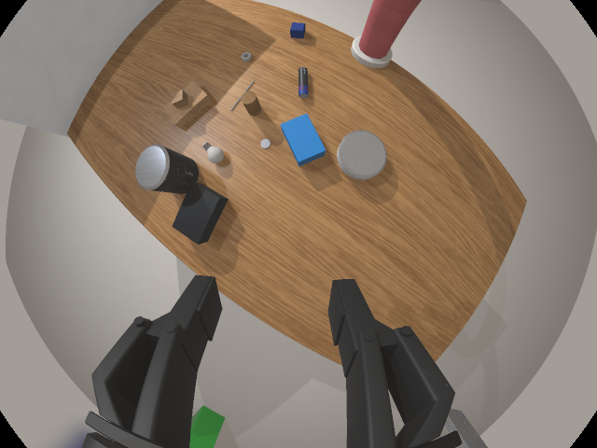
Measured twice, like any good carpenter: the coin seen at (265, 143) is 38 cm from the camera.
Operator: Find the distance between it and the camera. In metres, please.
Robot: 0.38 m.
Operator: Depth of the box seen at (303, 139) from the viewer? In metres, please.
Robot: About 0.345 m.
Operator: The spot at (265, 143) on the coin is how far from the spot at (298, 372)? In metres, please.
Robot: About 1.518 m.
